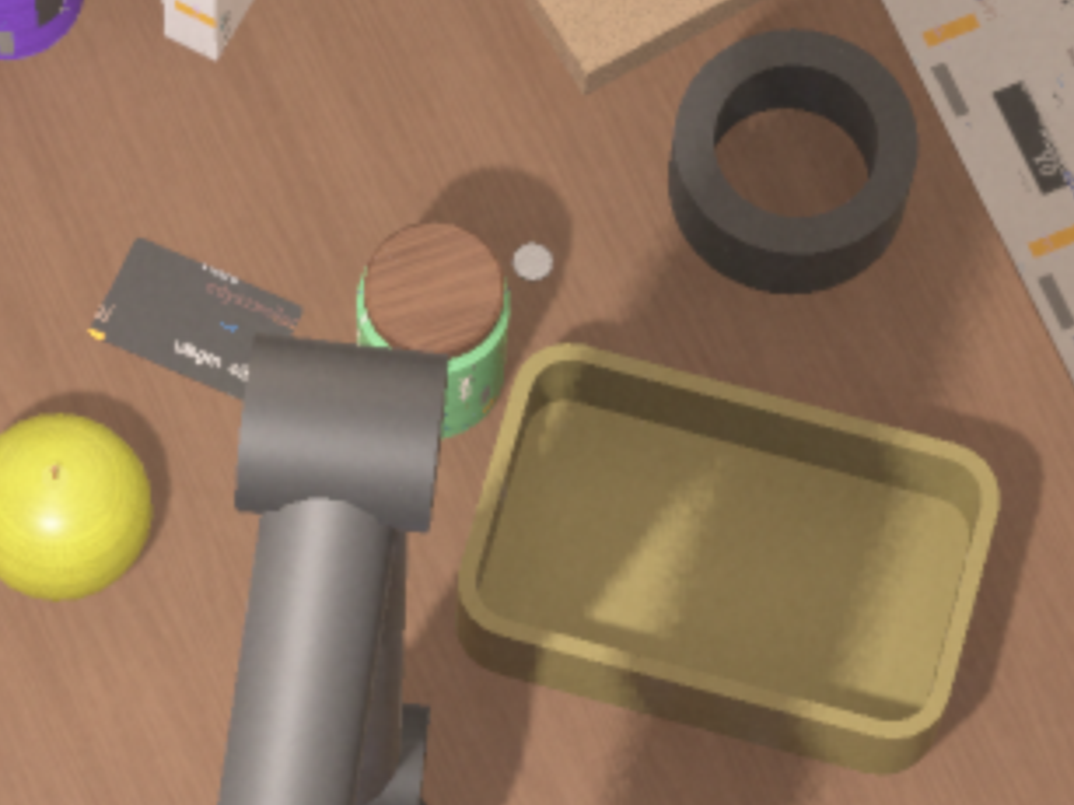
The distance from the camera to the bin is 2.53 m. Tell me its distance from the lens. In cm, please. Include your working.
Distance = 253.0 cm (as stated)
Answer: 253.0 cm
